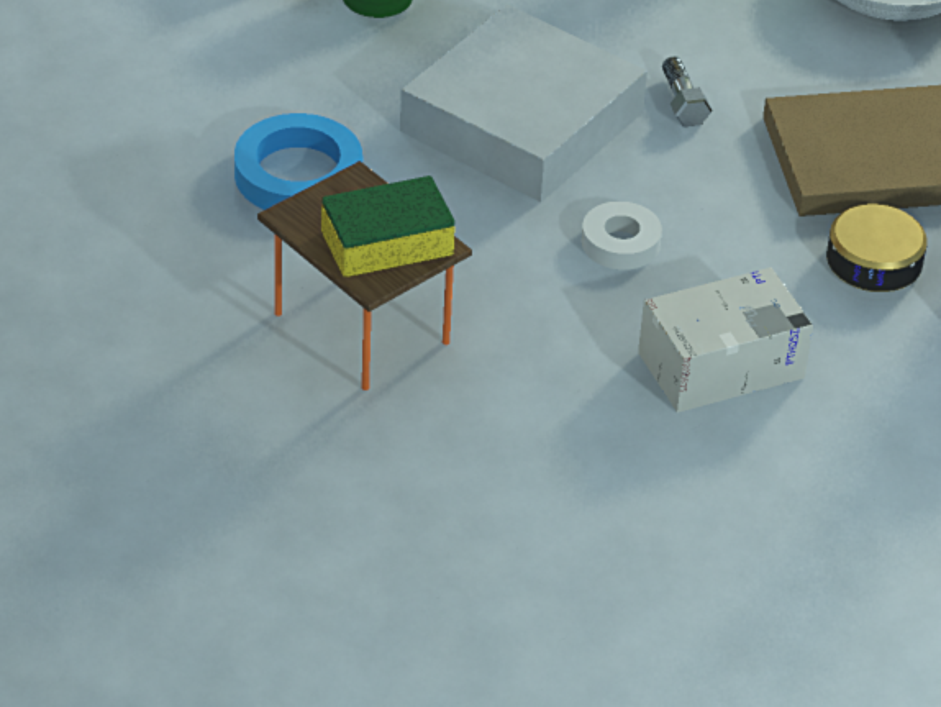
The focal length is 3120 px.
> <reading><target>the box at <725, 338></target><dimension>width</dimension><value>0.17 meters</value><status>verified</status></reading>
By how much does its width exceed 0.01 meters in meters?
0.16 meters
